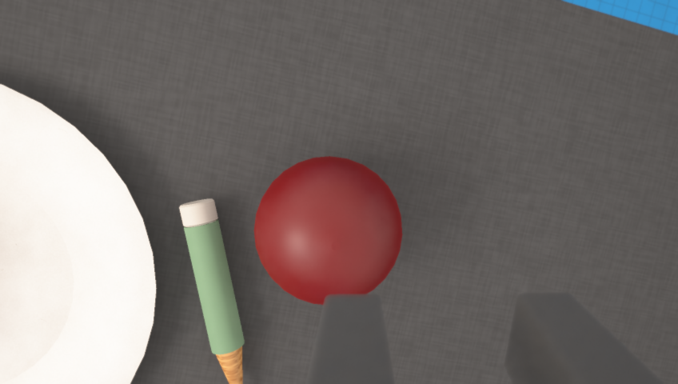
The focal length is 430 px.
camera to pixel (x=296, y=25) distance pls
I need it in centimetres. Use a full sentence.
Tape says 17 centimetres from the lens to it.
The distance between the lens and pixel (x=296, y=25) is 17 centimeters.
